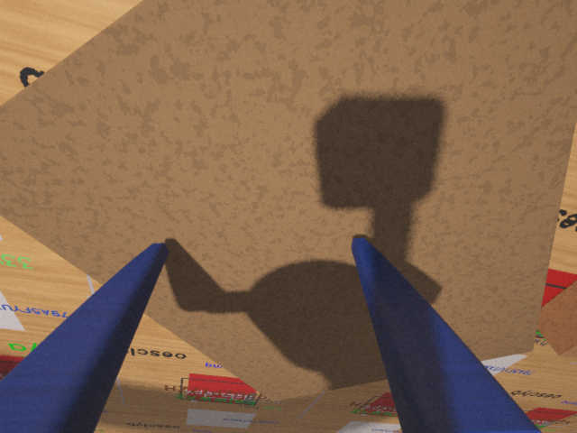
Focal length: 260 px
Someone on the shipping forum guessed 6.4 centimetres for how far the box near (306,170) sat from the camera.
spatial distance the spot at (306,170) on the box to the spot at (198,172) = 3.6 centimetres
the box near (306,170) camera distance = 8.8 centimetres
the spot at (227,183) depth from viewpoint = 9.1 centimetres
